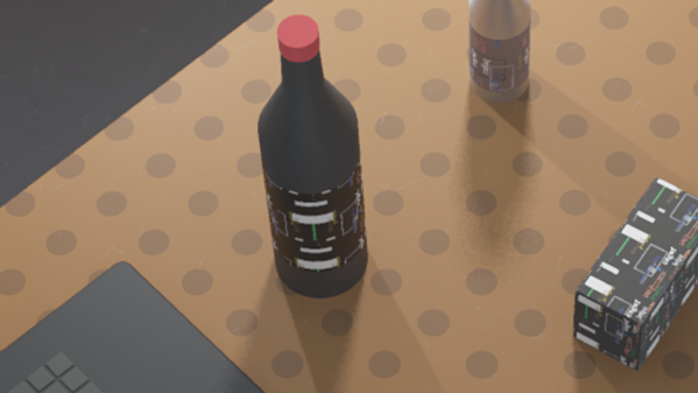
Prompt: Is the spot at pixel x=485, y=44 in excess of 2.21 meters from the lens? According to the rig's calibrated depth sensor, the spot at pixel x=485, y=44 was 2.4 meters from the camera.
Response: yep

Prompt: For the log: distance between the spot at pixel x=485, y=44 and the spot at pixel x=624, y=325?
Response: about 0.33 meters

